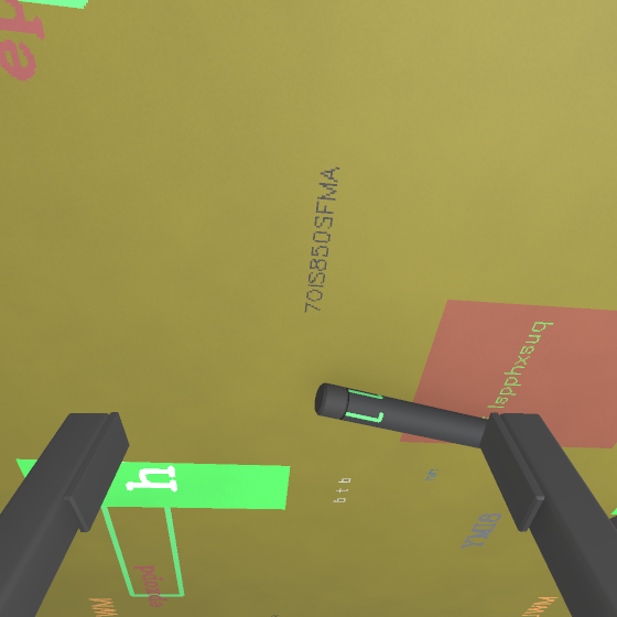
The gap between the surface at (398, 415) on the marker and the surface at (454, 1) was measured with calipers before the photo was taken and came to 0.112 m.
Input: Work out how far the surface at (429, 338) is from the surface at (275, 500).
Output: 0.103 m.
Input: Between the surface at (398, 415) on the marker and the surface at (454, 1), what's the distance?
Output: 0.112 m.
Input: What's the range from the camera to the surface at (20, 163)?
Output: 0.094 m.
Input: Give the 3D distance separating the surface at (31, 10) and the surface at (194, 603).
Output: 0.273 m.
